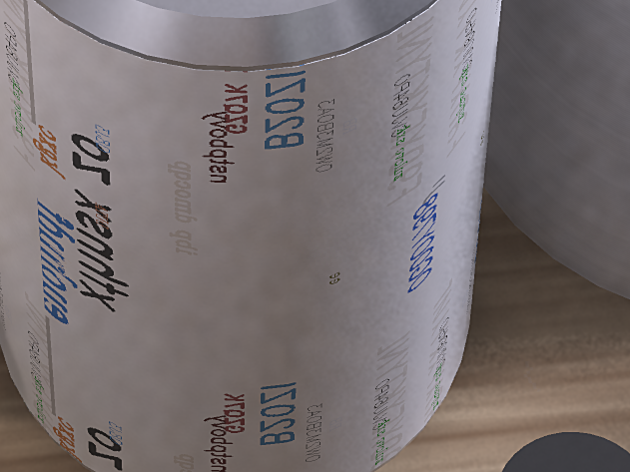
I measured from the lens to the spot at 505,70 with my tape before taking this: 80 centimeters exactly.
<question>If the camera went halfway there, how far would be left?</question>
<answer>40 centimeters</answer>
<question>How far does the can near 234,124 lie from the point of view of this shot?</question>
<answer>approx. 68.4 centimeters</answer>
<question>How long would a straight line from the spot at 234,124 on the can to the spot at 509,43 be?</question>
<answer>approx. 11.9 centimeters</answer>
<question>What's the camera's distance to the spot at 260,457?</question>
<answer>approx. 78.1 centimeters</answer>
